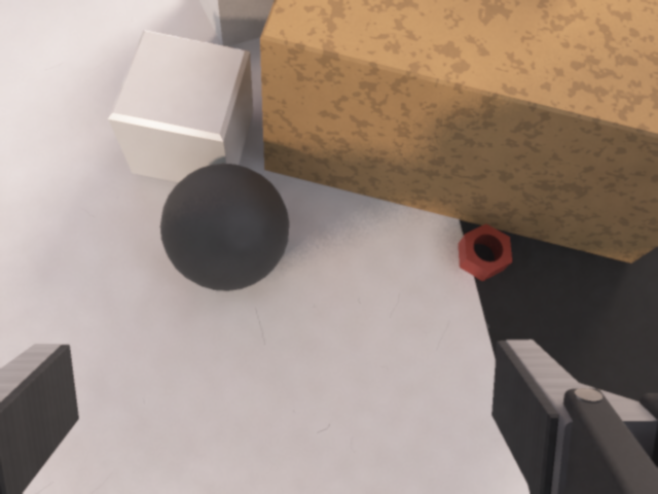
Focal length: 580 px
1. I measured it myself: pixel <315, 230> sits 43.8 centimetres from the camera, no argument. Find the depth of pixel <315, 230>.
Pixel <315, 230> has a depth from the camera of 43.8 centimetres.
